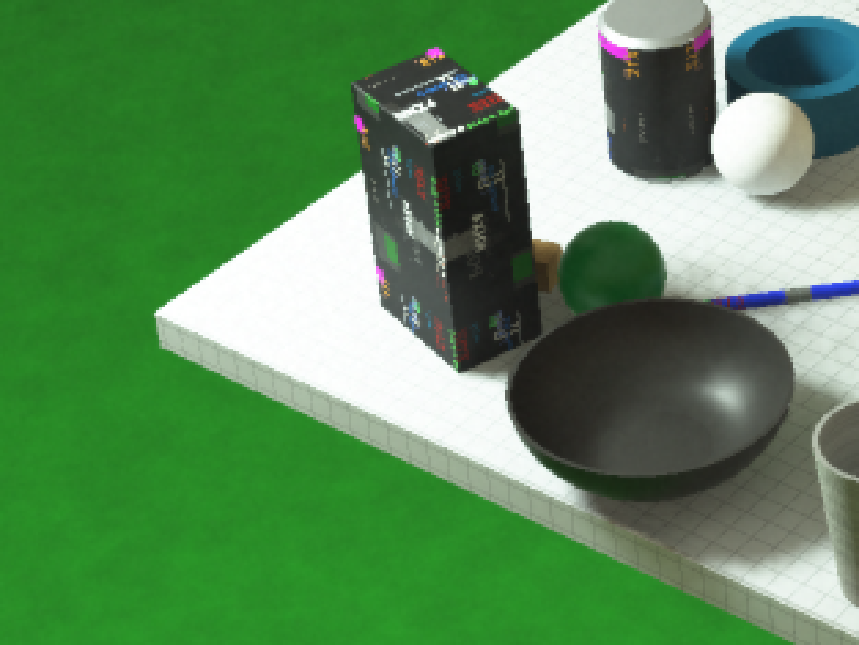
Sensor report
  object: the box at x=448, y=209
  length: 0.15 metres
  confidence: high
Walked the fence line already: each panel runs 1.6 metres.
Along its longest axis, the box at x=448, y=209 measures 0.15 metres.
